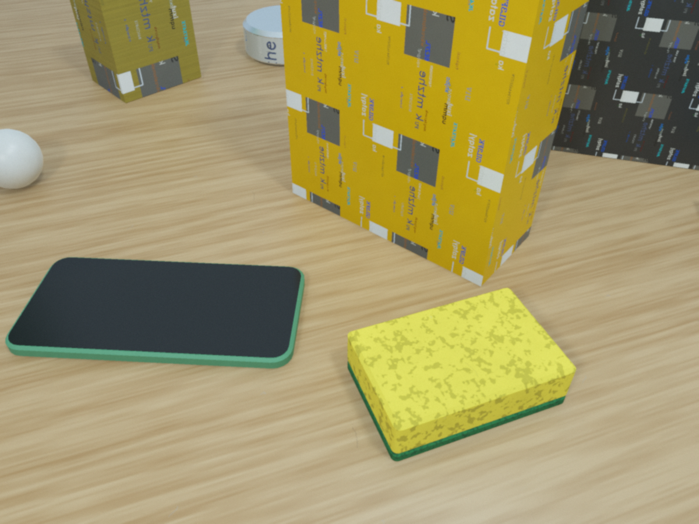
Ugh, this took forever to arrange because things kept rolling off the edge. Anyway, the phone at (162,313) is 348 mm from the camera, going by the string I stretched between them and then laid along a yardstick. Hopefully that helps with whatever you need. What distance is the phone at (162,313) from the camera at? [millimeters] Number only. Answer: 348
